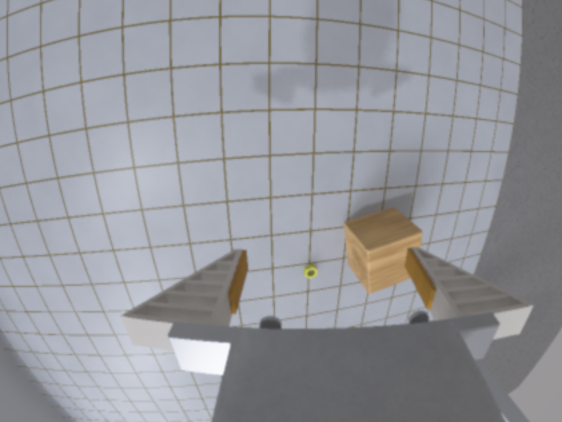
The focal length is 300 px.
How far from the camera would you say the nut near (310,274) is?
309 mm.

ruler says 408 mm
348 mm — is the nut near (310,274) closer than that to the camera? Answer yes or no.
No.

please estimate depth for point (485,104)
356 mm.

